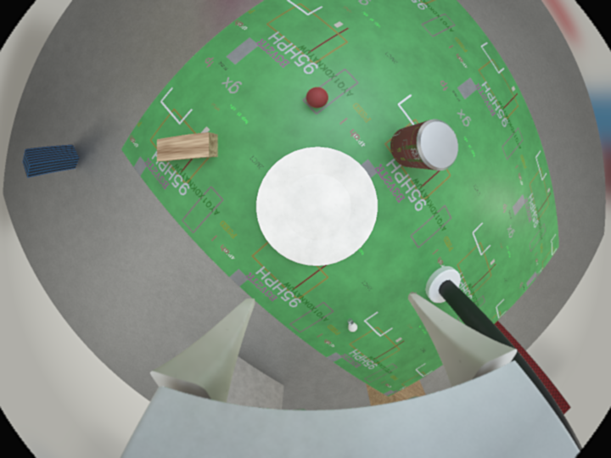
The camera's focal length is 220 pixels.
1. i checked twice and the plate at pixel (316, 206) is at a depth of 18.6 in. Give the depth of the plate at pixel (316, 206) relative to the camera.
18.6 in from the camera.
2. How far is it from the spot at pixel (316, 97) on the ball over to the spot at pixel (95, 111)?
It comes to 104.2 in.
